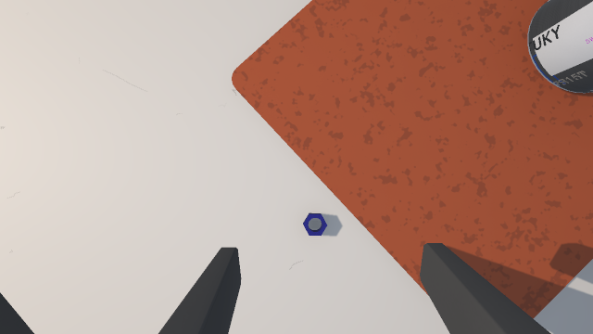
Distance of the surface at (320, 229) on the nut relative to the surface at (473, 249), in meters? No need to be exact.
about 0.1 metres
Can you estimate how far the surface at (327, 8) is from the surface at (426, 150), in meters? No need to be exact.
about 0.11 metres
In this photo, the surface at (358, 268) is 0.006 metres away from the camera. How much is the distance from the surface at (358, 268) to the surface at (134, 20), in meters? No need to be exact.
about 0.22 metres
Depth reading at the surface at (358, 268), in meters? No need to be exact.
About 0.17 metres, going by the photo. Is 0.006 metres a typo?
